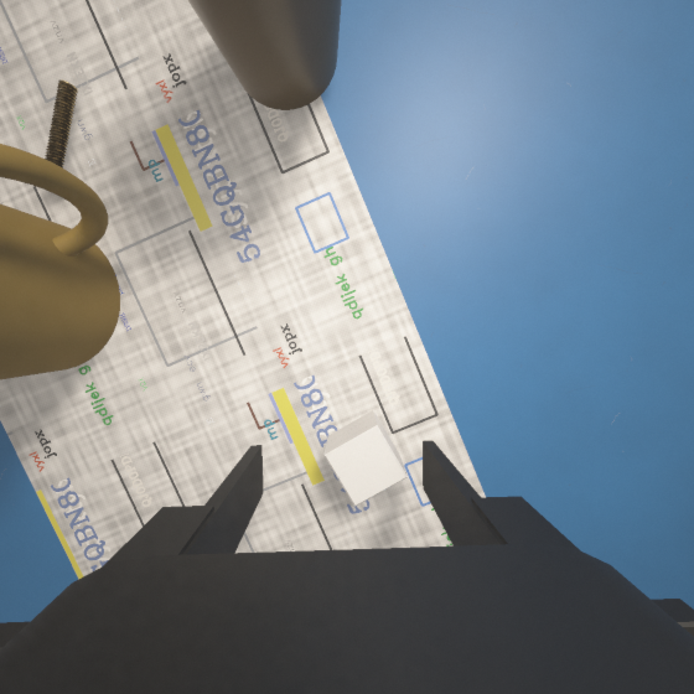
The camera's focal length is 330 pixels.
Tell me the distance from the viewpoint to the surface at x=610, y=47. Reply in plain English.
That's 17.1 cm.
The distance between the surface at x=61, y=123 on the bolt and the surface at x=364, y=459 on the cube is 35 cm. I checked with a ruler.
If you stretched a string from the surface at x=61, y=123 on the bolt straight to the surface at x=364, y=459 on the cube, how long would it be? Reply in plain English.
I get 35 cm.
